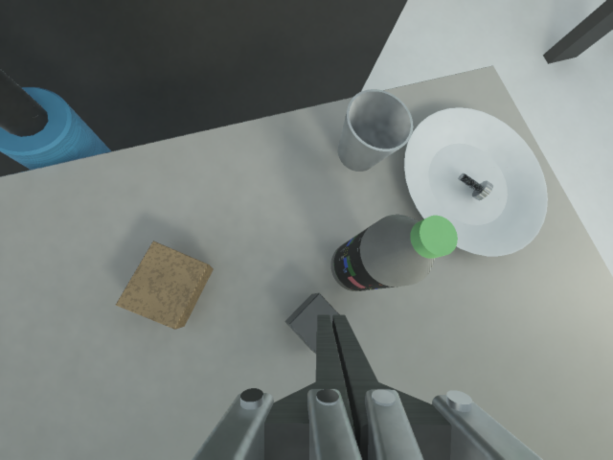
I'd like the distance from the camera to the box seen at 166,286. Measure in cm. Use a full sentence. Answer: Along the camera's viewing axis, the box seen at 166,286 is 29.5 centimeters out.
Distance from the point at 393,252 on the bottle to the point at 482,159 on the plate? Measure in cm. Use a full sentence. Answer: Between the point at 482,159 on the plate and the point at 393,252 on the bottle, the distance is 32.9 centimeters.
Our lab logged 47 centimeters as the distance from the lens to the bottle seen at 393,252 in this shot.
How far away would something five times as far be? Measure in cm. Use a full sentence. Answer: It works out to 235 centimeters.
